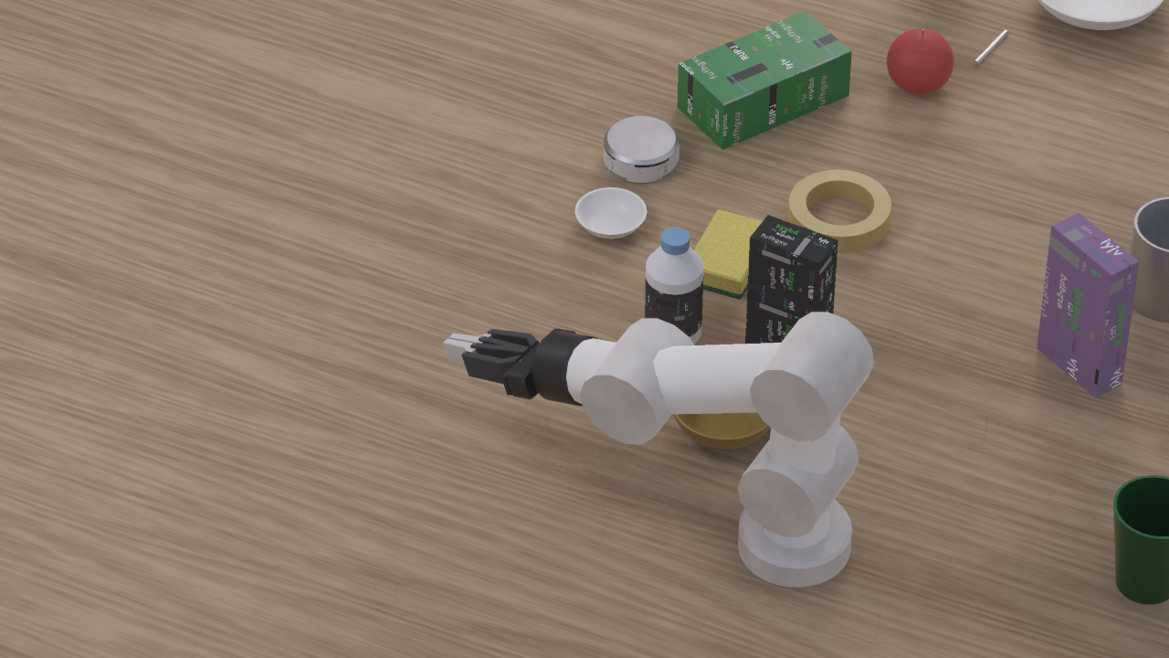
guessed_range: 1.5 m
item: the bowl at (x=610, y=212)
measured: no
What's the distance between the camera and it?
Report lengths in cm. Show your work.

Real size ≈ 7.8 cm
Edge pixels: (575, 212), (646, 212)
Size in pixels = 646 - 575 = 71 px
Focal length ≈ 3590 px
Depth = focal length × real size / size in pixels = 3590 × 7.8 / 71 = 394.4 cm
